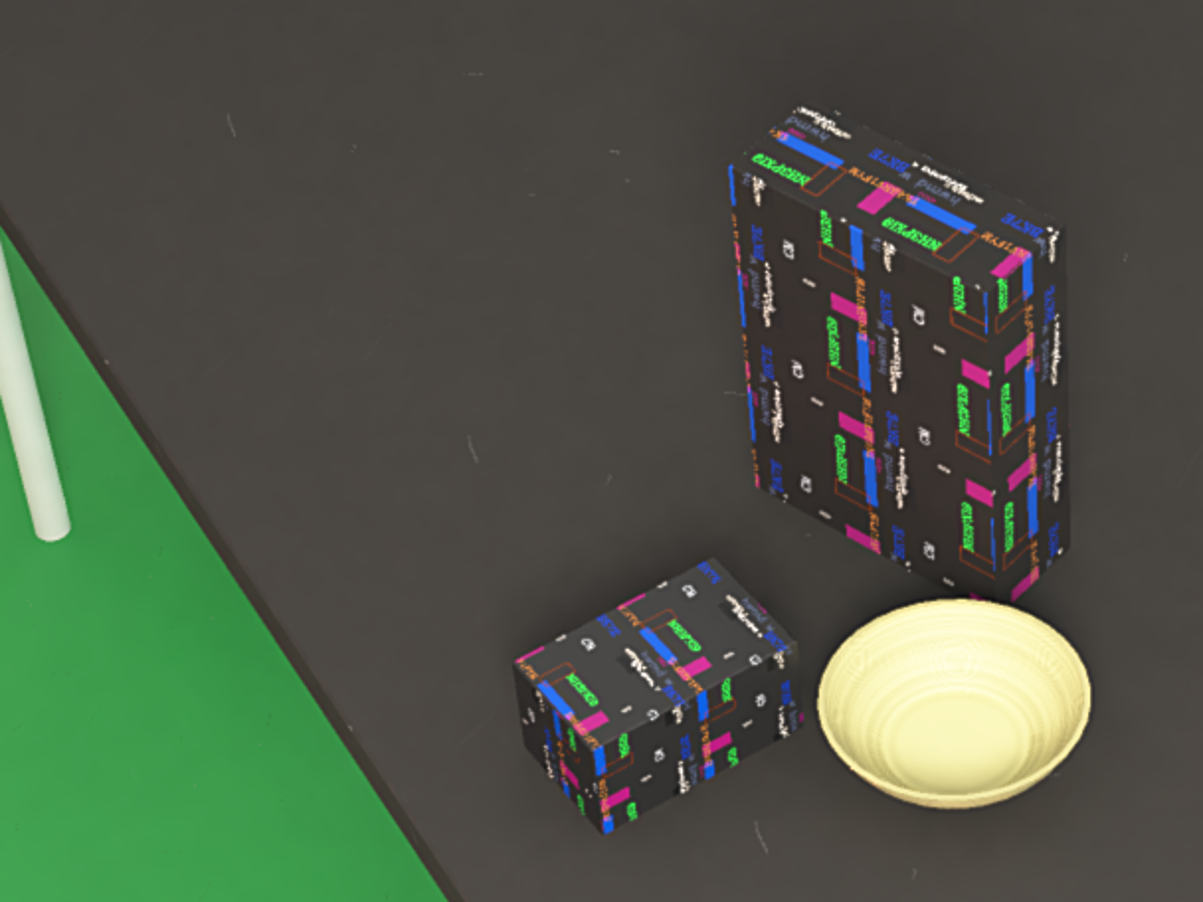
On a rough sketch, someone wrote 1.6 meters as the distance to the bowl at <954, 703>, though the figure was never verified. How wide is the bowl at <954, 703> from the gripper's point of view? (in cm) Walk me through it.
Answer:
Depth ~ 212.7 cm
Edges: (820, 704), (1089, 704)
Apparent span = 1089 - 820 = 269 px
Focal length ~ 4390 px
Physical span = depth * apparent span / focal length = 212.7 * 269 / 4390 = 13.0 cm
